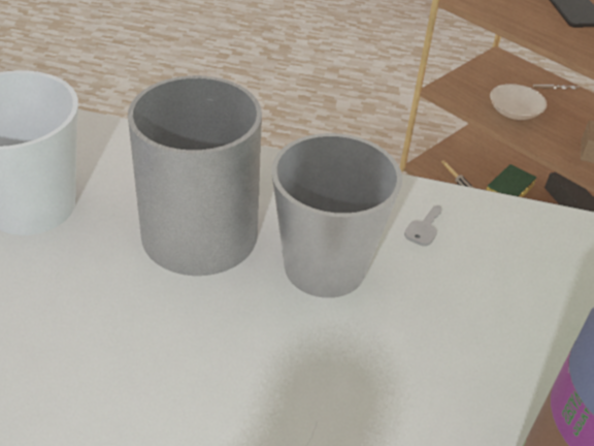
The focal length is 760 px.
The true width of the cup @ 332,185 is 67 mm.
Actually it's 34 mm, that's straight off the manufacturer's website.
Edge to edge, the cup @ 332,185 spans 34 mm.
